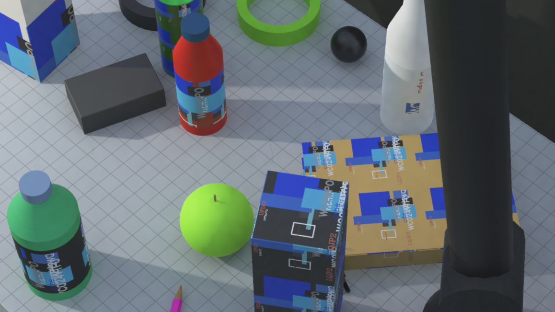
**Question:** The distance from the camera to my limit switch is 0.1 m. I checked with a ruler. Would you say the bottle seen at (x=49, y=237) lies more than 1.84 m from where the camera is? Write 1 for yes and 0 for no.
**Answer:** 0

